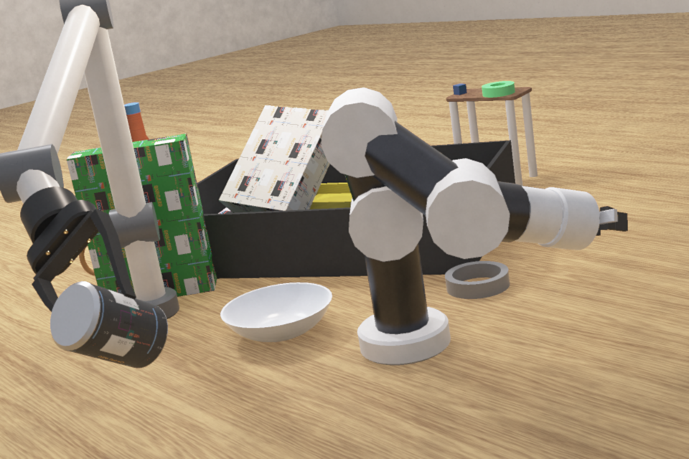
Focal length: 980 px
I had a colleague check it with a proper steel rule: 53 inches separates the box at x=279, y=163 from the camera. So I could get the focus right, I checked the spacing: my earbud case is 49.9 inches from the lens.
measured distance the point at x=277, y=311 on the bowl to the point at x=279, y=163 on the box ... 10.4 inches
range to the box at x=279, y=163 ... 53 inches
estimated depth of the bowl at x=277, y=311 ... 45.7 inches
